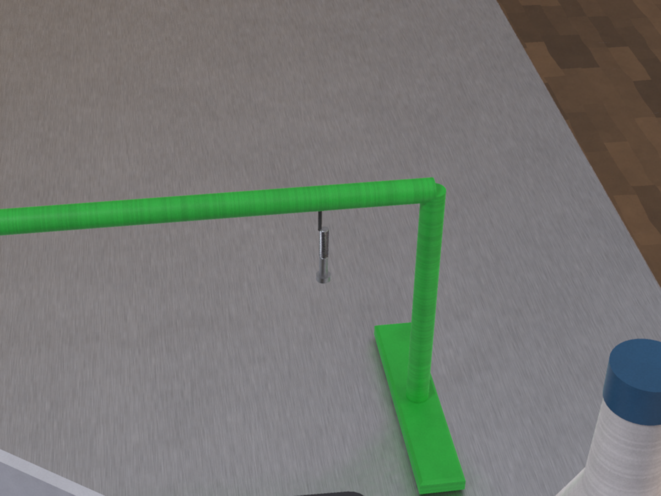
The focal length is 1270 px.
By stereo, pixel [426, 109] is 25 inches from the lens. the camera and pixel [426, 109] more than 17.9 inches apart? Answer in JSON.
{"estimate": true}

